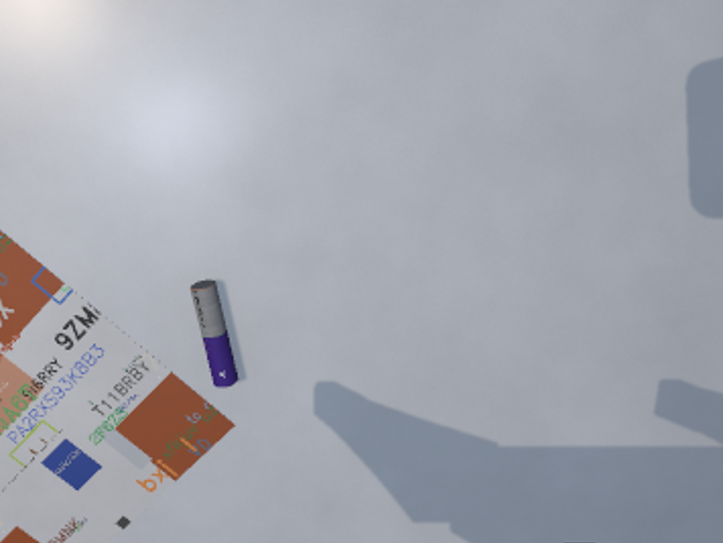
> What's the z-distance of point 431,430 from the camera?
29.1 cm
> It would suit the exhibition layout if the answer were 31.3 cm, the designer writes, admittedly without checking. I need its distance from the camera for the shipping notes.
29.1 cm
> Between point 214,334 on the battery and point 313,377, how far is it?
4.8 cm
